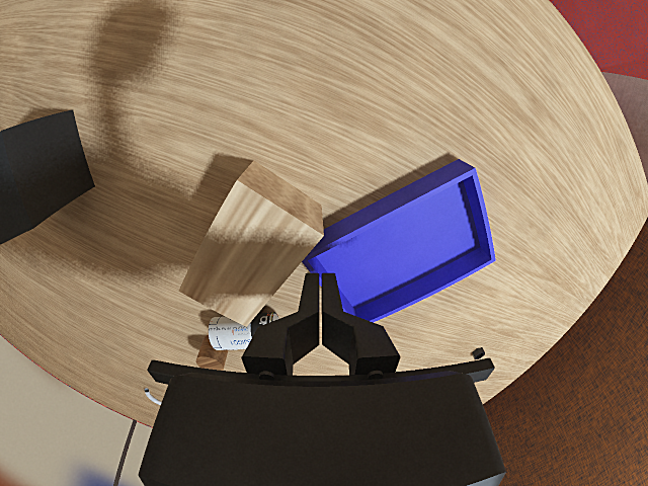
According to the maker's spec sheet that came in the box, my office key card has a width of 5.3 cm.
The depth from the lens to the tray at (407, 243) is 16.4 cm.
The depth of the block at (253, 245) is 12.3 cm.
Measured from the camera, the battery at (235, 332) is 17.5 cm away.
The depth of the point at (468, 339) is 22.9 cm.
